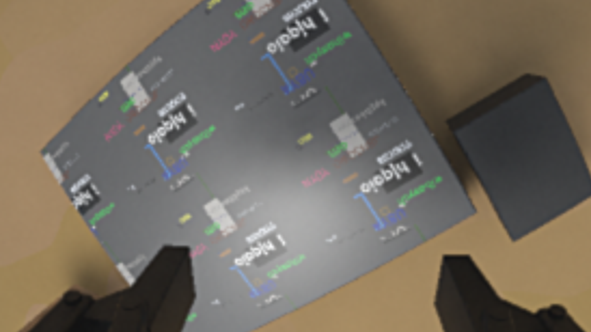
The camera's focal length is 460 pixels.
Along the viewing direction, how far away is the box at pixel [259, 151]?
about 17.6 cm
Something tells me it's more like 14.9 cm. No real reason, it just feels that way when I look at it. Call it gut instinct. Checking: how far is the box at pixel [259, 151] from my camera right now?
about 17.6 cm
